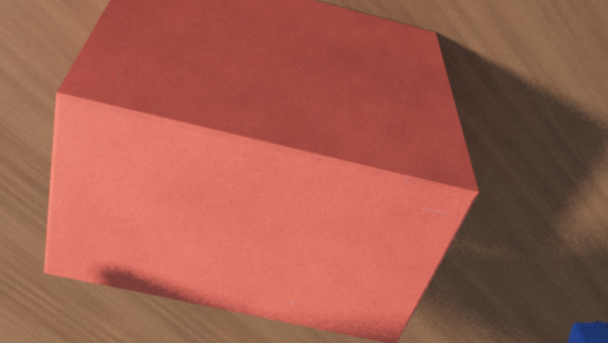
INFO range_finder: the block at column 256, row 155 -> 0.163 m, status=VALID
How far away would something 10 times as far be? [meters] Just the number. 1.63
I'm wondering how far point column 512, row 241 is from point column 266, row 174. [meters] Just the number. 0.158
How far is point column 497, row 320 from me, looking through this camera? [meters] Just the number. 0.319
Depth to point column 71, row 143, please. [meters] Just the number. 0.162
